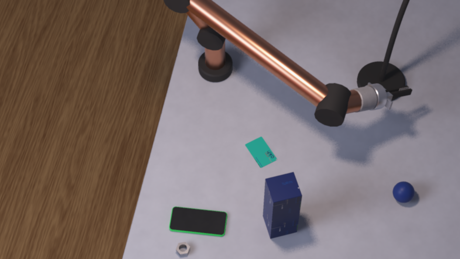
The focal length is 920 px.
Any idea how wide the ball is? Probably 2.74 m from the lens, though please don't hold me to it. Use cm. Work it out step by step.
Distance ≈ 239.7 cm
Opposite edges: (393, 192), (414, 192)
Size in the image = 414 - 393 = 21 px
Physical size = distance · size in the image / focal length = 239.7 · 21 / 920 = 5.5 cm
